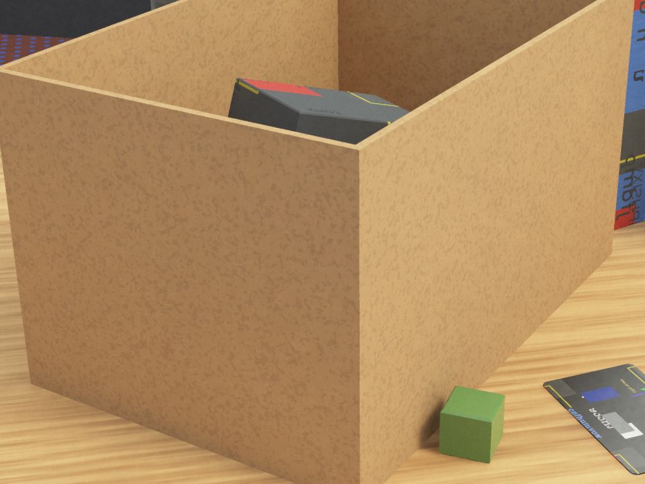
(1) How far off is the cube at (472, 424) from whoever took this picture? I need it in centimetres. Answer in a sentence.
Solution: The camera is separated from the cube at (472, 424) by 60 cm.
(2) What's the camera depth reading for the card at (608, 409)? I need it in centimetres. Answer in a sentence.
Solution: Along the camera's viewing axis, the card at (608, 409) is 64.5 cm out.
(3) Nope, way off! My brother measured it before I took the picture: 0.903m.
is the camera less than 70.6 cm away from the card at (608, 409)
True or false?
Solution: False.
